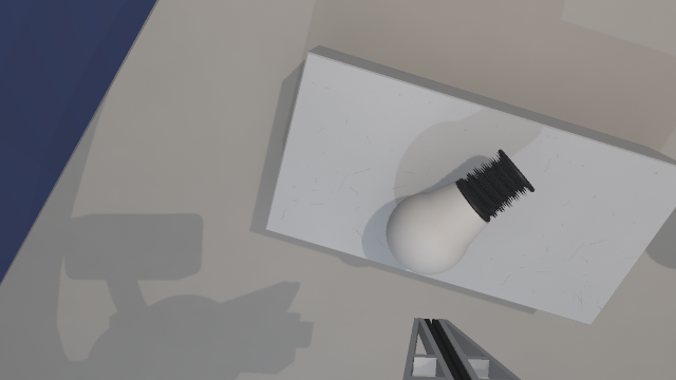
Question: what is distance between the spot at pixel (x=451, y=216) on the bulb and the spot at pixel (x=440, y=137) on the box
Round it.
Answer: Straight line: 2 inches.

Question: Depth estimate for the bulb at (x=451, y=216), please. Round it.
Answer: 7 inches.

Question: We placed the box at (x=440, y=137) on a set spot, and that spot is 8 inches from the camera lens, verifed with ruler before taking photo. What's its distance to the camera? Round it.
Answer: No need to estimate: it's 8 inches.

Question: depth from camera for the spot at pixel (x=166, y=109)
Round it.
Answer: It's 10 inches away.

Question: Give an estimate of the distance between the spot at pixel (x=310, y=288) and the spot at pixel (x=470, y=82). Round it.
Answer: It comes to 7 inches.

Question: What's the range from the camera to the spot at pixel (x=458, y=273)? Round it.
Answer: The camera is 9 inches from the spot at pixel (x=458, y=273).

